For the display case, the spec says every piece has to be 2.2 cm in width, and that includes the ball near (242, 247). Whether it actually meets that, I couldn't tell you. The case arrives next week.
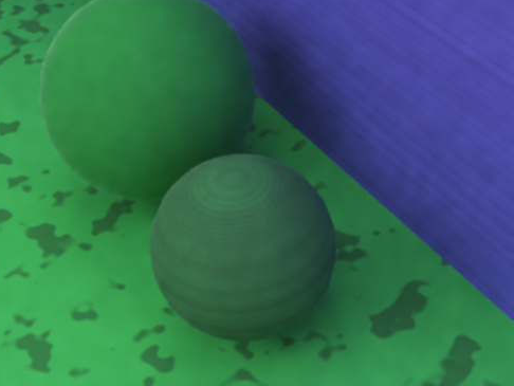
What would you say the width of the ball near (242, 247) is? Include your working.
Depth ≈ 26.8 cm
Edges: (153, 265), (333, 229)
Size in pixels = √((333 - 153)² + (265 - 229)²) = 184 px
Focal length ≈ 1200 px
Actual size = depth · size in pixels / focal length = 26.8 · 184 / 1200 = 4.1 cm
